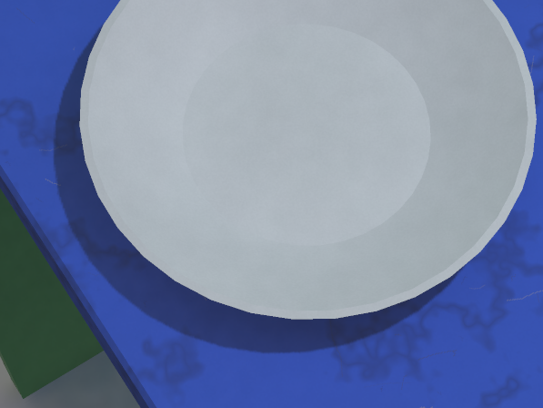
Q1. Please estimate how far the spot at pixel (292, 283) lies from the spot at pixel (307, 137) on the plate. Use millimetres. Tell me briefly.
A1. It's about 63 mm.

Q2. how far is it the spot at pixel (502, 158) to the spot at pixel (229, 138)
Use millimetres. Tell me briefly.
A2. Somewhere around 100 mm.

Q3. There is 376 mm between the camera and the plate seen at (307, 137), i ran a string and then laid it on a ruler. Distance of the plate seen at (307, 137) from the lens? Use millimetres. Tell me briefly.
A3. The camera is 376 mm from the plate seen at (307, 137).

